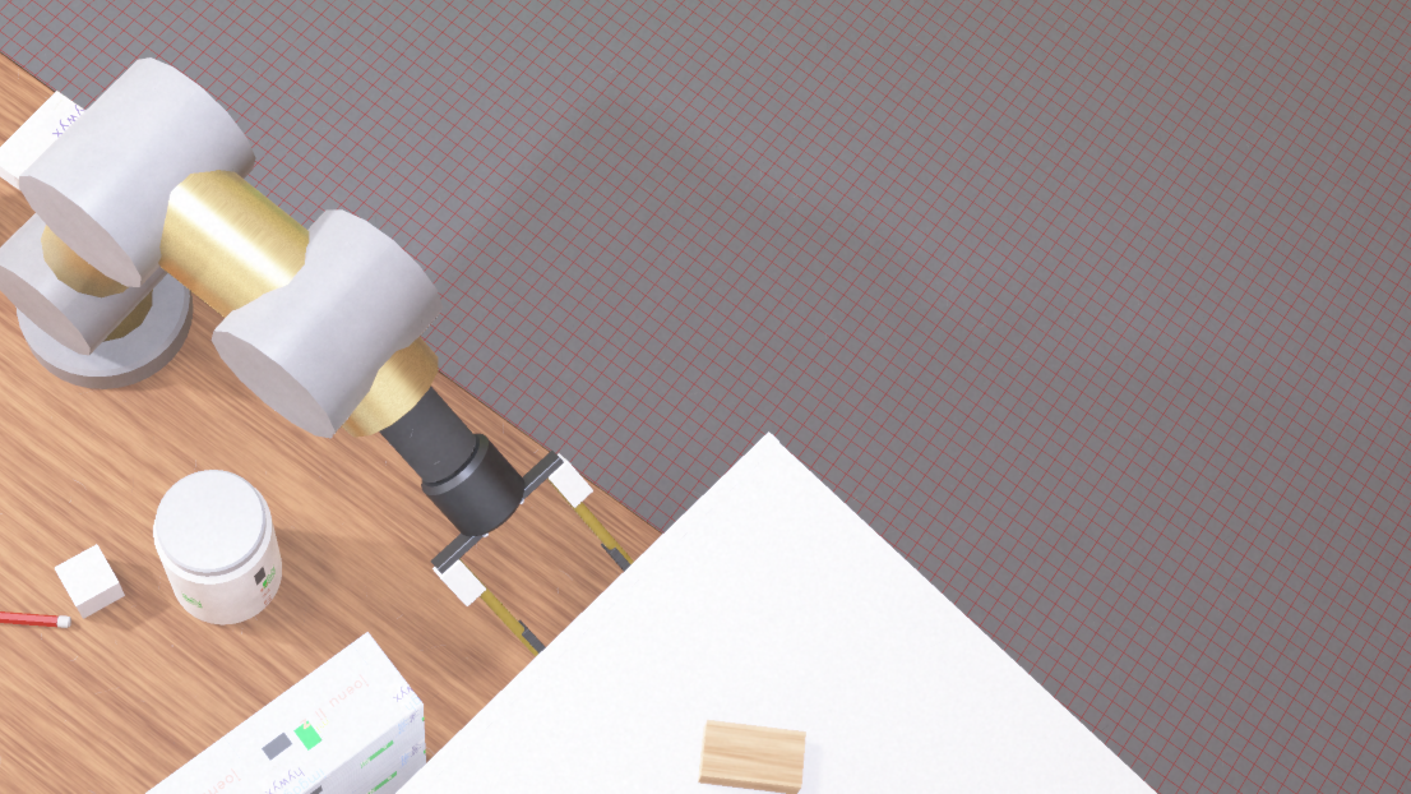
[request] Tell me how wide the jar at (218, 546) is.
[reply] 0.084 m
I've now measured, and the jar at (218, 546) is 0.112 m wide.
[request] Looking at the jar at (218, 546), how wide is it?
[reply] 0.112 m
